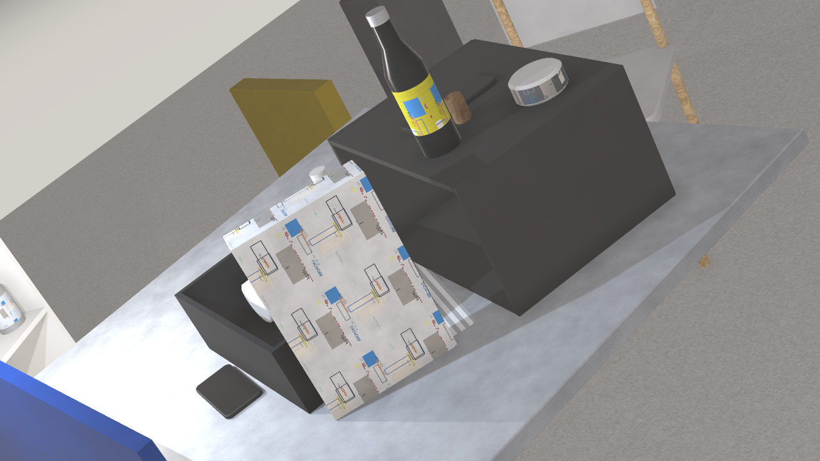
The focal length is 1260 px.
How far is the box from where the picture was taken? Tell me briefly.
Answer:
About 1.75 m from the camera.
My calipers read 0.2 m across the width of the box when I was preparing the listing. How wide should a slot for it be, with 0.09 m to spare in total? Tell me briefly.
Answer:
Going by the figure you gave, it's 0.29 m.
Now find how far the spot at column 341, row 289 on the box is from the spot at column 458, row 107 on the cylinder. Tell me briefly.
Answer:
I get 0.33 m.
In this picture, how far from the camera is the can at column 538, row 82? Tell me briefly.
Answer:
1.75 m.
